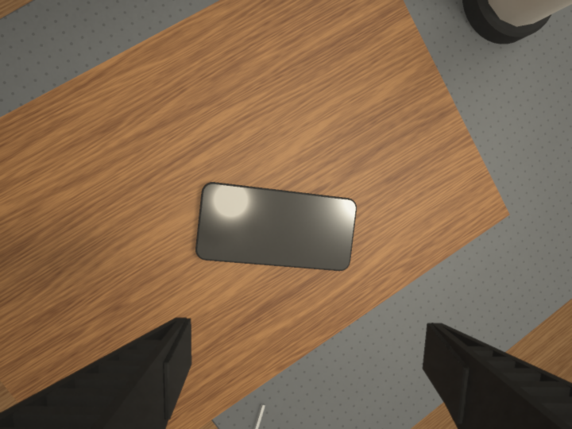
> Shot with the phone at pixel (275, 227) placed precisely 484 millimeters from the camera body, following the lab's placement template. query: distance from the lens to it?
484 millimeters
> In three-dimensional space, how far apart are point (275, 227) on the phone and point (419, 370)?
294 millimeters
